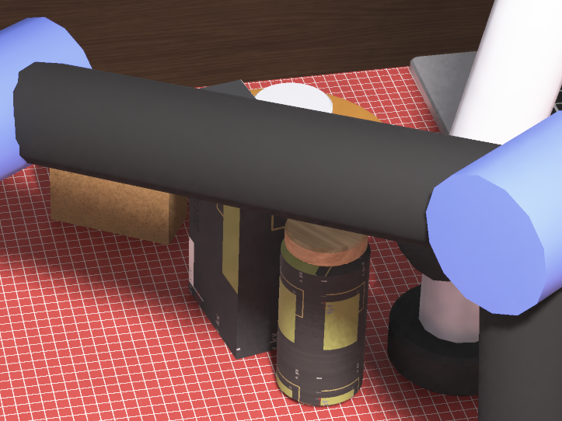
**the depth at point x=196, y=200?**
5.9 ft

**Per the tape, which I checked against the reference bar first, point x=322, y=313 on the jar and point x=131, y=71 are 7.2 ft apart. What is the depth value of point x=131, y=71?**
12.8 ft

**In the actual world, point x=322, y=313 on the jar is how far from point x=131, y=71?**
7.2 ft

